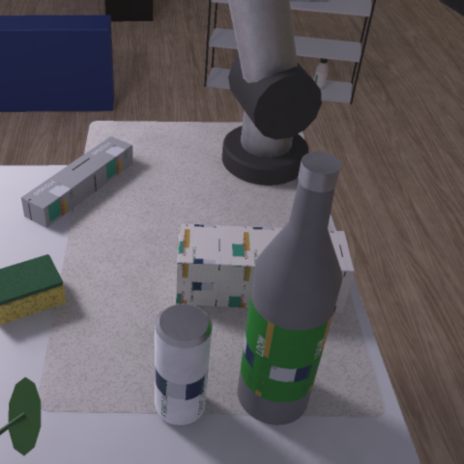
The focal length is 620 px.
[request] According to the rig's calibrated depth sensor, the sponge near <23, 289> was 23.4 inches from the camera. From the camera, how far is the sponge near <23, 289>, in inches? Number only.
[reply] 23.4
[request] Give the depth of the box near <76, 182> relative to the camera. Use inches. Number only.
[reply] 28.7
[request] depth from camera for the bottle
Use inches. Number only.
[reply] 16.7
